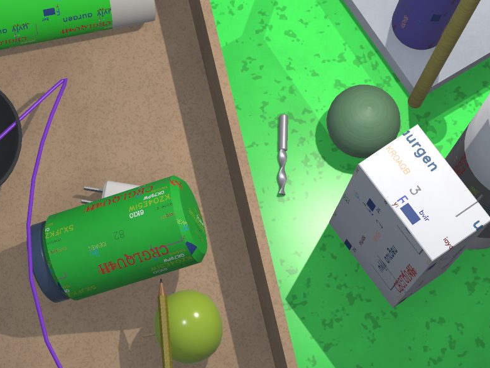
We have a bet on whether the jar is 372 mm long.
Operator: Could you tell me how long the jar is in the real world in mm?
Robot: close to 150 mm
